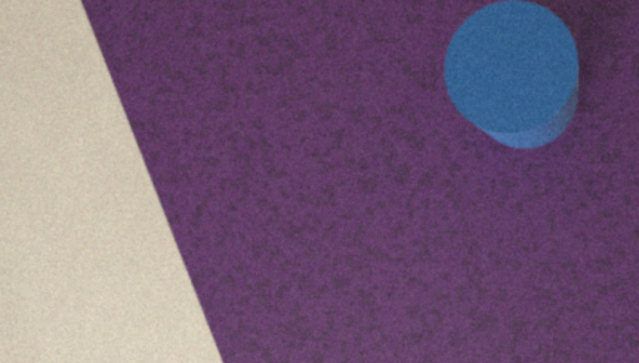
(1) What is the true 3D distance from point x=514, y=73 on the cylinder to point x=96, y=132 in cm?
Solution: 16.8
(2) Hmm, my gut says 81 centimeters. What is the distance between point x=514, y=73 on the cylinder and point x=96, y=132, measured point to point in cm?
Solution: 16.8
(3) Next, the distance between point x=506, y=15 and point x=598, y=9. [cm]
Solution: 6
